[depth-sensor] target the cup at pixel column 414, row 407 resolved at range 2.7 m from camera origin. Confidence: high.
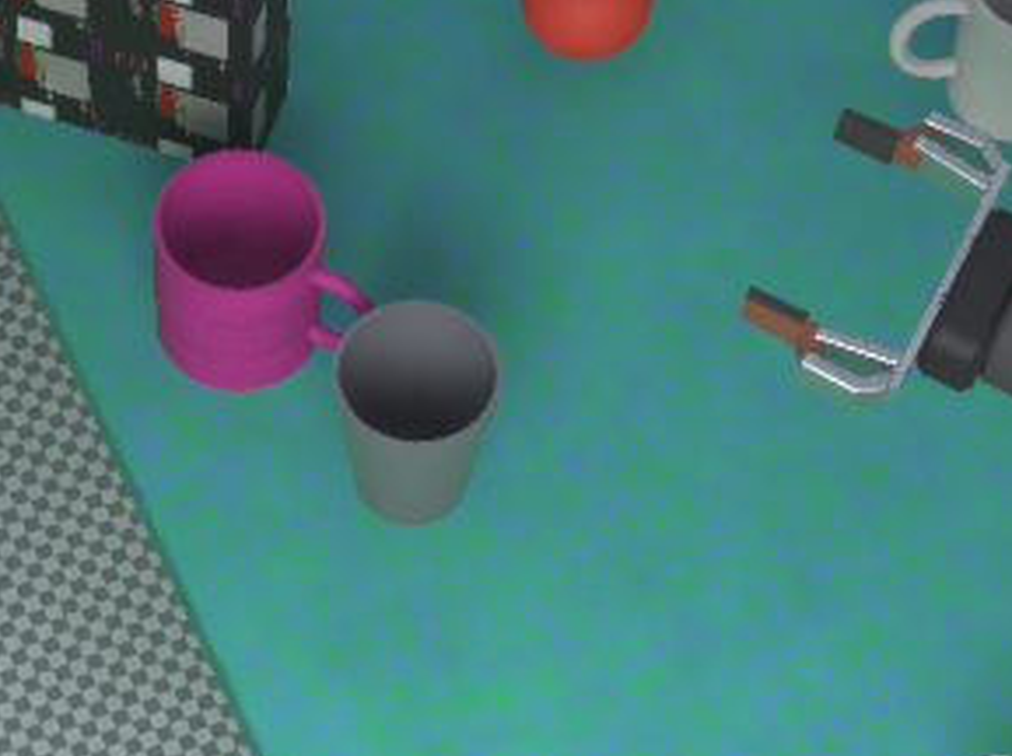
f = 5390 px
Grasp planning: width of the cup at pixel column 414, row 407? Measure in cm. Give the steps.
Distance = 270.0 cm (as stated)
Edges: (341, 413), (491, 413)
Size in pixels = 491 - 341 = 150 px
Physical size = distance * size in pixels / focal length = 270.0 * 150 / 5390 = 7.5 cm
